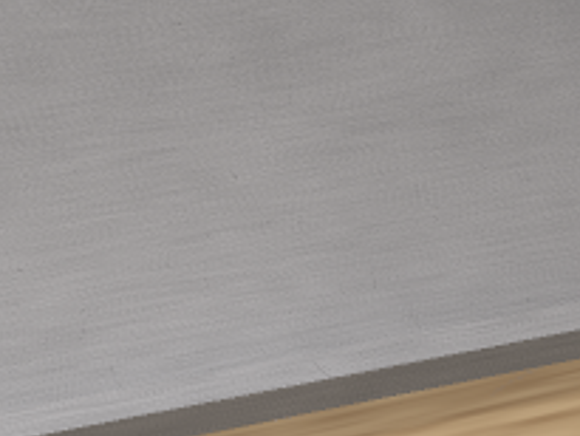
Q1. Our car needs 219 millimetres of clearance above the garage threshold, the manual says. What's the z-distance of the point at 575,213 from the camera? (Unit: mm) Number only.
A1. 259

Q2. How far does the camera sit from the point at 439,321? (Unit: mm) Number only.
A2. 229

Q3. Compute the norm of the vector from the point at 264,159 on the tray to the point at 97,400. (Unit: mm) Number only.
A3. 97

